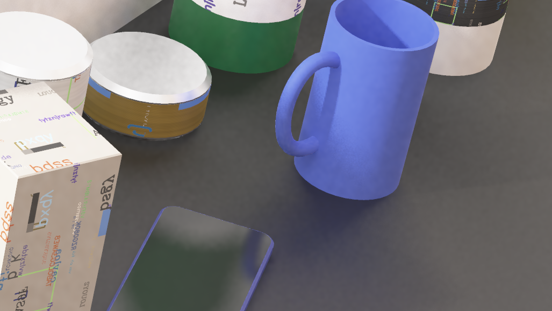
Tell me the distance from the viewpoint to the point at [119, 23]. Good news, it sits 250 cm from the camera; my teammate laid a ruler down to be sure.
250 cm
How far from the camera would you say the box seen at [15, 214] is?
196 cm
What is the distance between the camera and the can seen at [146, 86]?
233 cm
